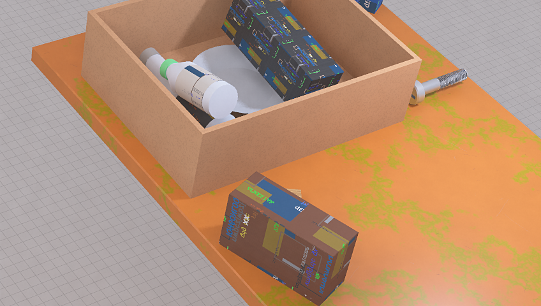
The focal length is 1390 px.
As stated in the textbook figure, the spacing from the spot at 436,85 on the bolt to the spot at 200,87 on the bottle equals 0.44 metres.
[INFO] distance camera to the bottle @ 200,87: 1.93 metres
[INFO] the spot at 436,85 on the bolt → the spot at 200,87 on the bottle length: 0.44 metres
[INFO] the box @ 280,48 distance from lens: 2.07 metres
